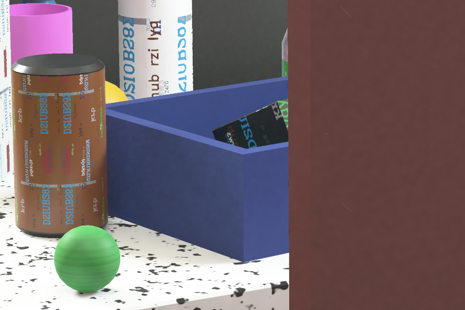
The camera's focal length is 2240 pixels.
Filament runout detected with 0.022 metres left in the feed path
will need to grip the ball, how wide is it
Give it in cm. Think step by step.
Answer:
Distance from the camera: about 143.8 cm
Opposite edges: (54, 258), (119, 258)
Apparent size = 119 - 54 = 65 px
Physical size = distance from the camera * apparent size / focal length = 143.8 * 65 / 2240 = 4.2 cm
